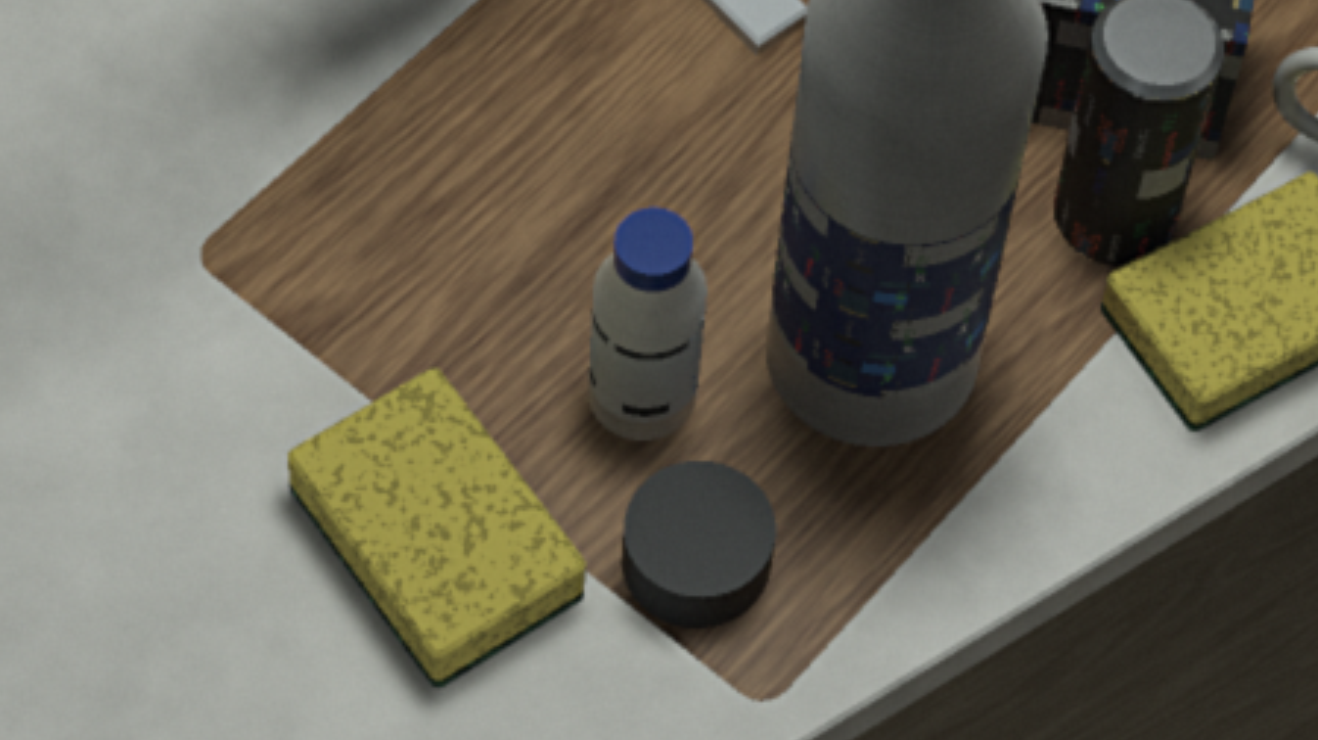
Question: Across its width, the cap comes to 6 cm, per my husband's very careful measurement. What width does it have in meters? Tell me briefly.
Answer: That's given as 0.06 meters.

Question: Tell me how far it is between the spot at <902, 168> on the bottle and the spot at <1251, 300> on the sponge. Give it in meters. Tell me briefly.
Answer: It comes to 0.26 meters.

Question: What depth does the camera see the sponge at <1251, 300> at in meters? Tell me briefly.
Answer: That's 1.64 meters.

